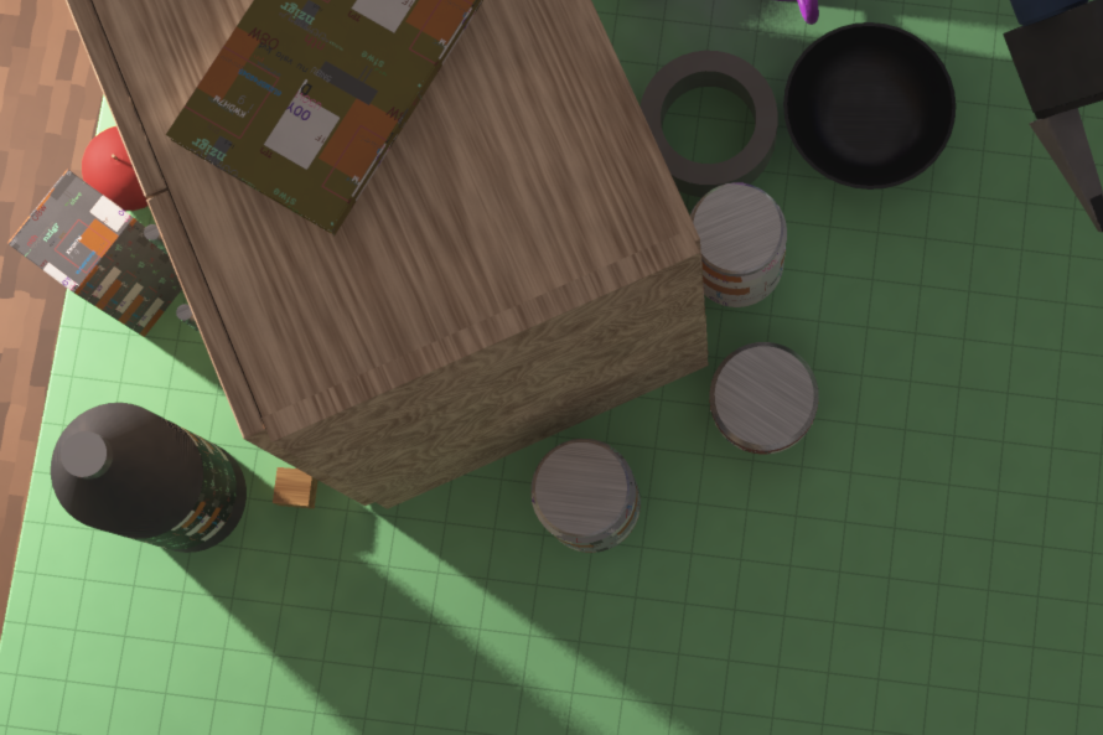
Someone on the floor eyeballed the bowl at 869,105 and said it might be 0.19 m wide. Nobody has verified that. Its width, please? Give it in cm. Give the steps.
Depth ≈ 188.3 cm
Edges: (783, 105), (954, 105)
Size in pixels = 954 - 783 = 171 px
Focal length ≈ 2360 px
Actual size = depth * size in pixels / focal length = 188.3 * 171 / 2360 = 13.6 cm
